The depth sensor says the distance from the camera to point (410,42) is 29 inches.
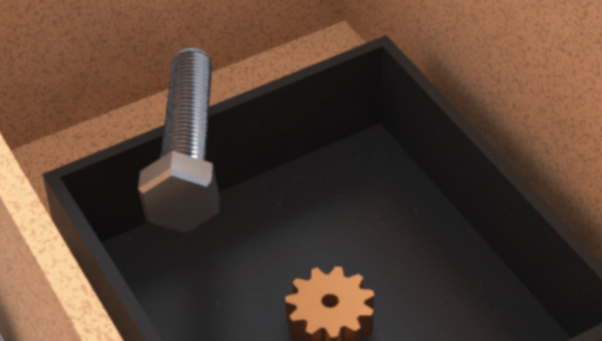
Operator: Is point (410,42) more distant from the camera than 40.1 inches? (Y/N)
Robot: N.
